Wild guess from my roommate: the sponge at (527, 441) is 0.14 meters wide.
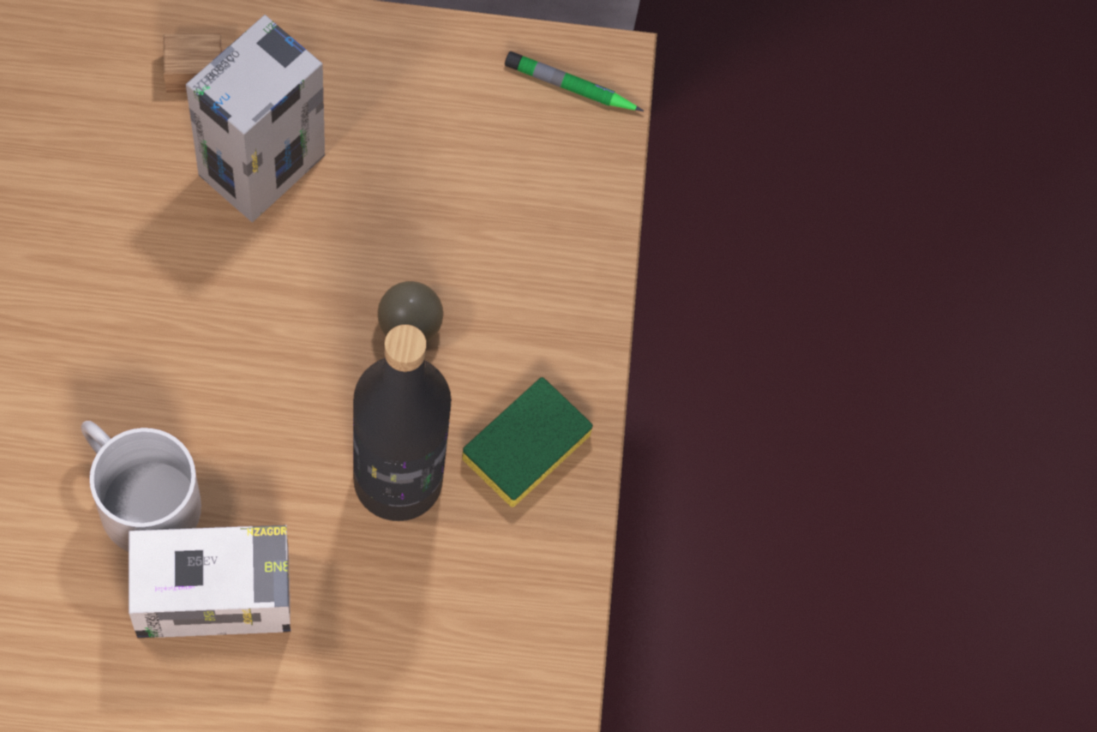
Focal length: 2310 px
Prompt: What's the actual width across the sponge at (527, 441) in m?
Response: 0.07 meters

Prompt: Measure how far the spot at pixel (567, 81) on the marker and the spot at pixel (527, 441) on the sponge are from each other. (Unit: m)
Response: 0.35 meters

